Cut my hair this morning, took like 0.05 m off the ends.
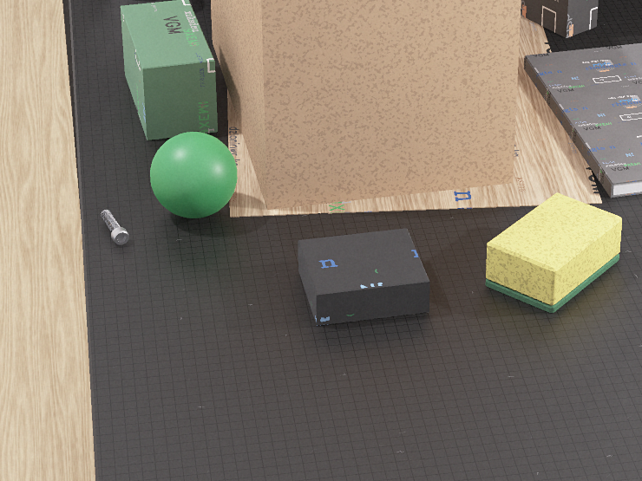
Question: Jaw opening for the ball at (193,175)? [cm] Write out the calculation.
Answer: Depth ~ 149.0 cm
Endpoints: (150, 175), (237, 175)
Size in the image = 237 - 150 = 87 px
Focal length ~ 1960 px
Physical size = depth * size in the image / focal length = 149.0 * 87 / 1960 = 6.6 cm
